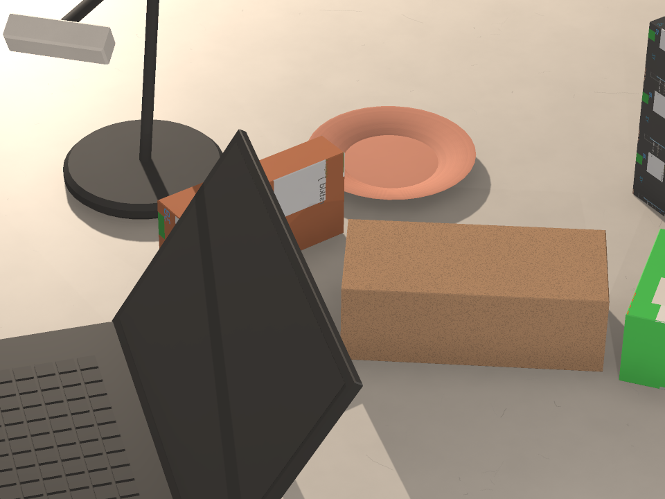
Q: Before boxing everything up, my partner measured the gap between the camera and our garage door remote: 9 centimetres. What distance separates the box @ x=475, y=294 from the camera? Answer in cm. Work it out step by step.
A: True size ≈ 12.8 cm
Opposite edges: (472, 364), (478, 225)
Size in the image = sqrt((478 - 472)^2 + (364 - 225)^2) = 139 px
Focal length ≈ 2400 px
Distance from the camera = focal length * true size / size in the image = 2400 * 12.8 / 139 = 221.0 cm
